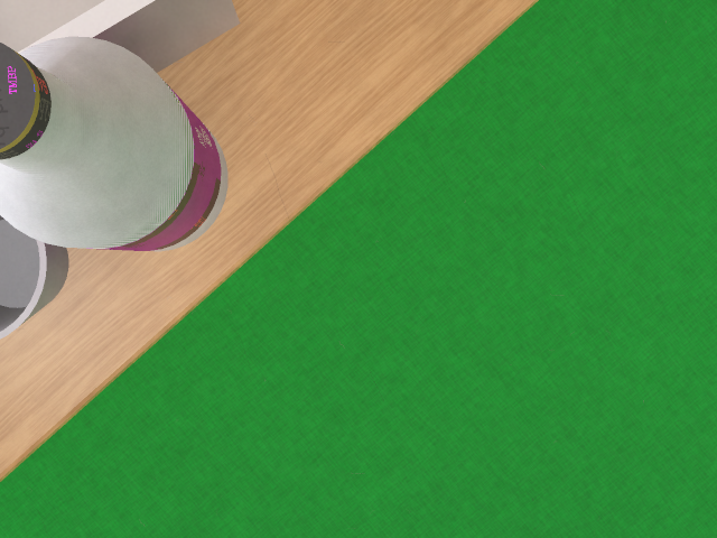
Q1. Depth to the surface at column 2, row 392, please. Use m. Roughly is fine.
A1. ~0.59m.

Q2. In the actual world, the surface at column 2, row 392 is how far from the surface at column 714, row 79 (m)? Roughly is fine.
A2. ~1.2m.

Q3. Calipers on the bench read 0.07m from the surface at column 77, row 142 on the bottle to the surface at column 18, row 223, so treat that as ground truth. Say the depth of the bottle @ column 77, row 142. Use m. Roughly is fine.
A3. ~0.35m.

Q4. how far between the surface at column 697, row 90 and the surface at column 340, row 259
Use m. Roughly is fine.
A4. ~0.54m.

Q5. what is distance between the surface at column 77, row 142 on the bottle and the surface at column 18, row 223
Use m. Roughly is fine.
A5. 0.07m.

